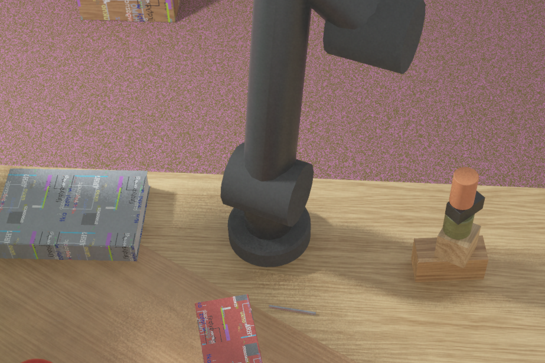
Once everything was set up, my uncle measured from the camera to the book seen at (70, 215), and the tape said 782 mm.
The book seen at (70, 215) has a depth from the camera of 782 mm.
